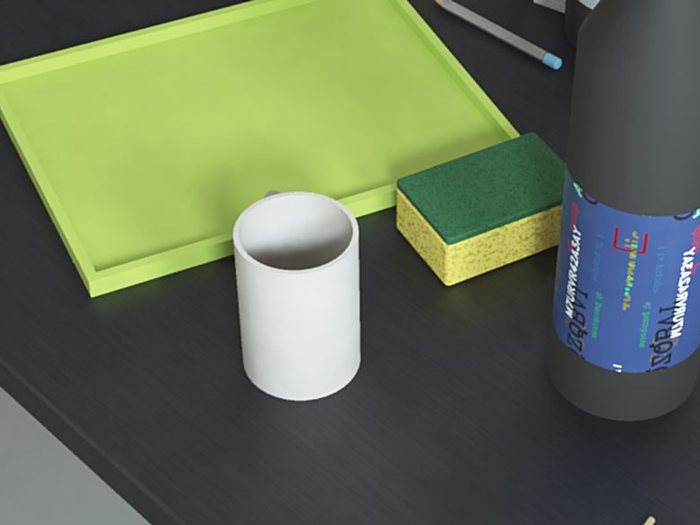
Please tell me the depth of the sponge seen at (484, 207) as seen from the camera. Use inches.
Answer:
43.4 inches.
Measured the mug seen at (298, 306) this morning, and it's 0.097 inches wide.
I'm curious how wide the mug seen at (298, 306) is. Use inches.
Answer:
I think there's been a mix-up: it looks like 2.7 inches, not 0.097 inches.
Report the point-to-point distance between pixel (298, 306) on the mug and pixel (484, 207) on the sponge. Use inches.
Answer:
6.7 inches.
